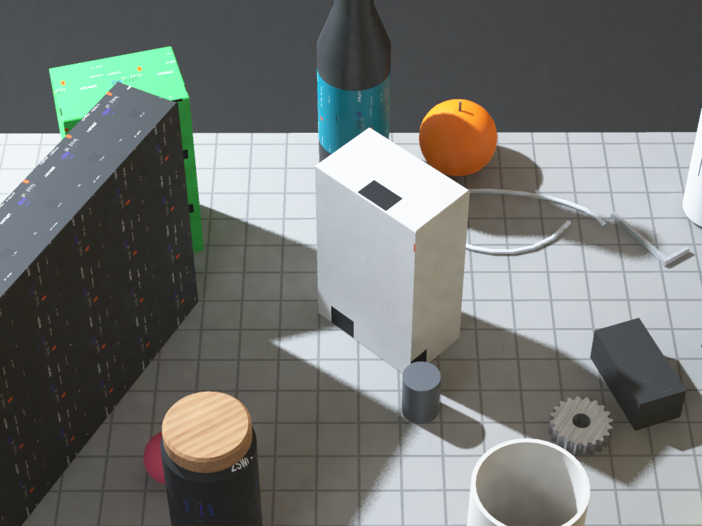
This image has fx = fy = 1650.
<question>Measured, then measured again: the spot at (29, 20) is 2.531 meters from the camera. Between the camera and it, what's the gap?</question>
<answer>2.531 meters</answer>
